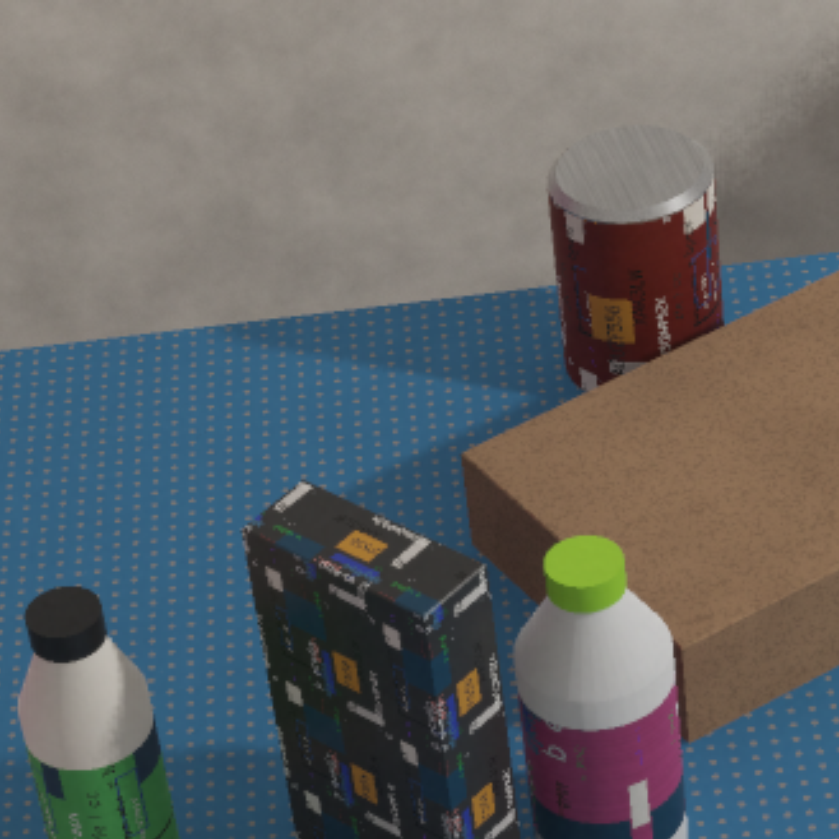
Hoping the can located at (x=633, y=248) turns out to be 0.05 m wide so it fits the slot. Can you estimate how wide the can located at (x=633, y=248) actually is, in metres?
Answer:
about 0.07 m
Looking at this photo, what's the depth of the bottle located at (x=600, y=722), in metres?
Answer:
about 1.36 m
